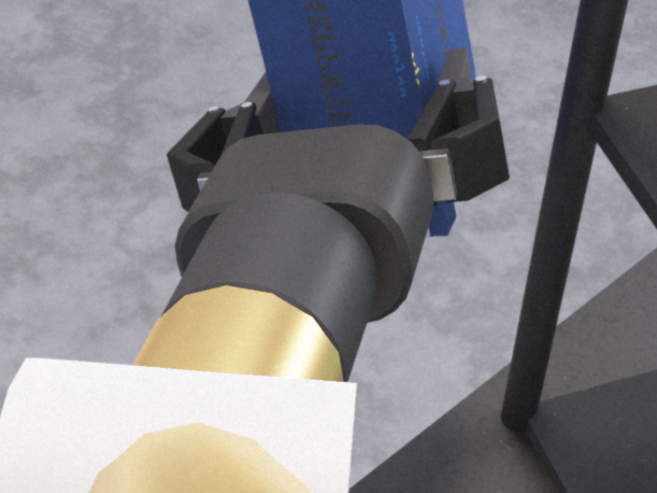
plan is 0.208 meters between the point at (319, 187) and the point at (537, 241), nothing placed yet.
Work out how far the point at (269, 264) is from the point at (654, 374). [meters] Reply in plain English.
0.431 meters
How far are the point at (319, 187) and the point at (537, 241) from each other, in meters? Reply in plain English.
They're about 0.234 meters apart.
